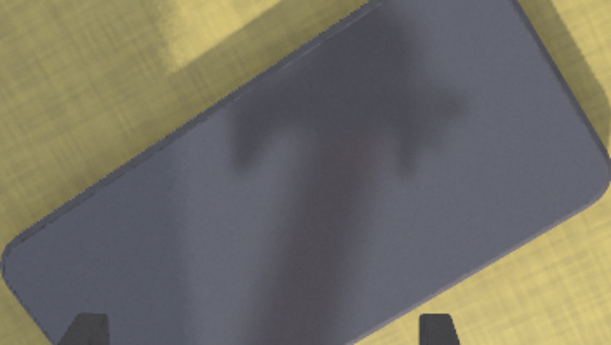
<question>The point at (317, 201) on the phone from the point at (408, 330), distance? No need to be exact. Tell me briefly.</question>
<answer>I get 5 cm.</answer>
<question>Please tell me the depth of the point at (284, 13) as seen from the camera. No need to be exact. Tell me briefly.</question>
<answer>It's roughly 24 cm from the lens.</answer>
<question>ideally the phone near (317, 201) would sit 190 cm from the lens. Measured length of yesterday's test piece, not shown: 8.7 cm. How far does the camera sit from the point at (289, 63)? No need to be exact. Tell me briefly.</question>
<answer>The depth is 24 cm.</answer>
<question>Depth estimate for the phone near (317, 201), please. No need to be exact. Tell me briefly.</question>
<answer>24 cm or so.</answer>
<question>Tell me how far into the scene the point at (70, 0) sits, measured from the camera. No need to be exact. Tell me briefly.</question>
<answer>Roughly 25 cm.</answer>
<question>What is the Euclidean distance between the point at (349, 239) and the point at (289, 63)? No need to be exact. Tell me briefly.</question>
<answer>Looks like 5 cm.</answer>
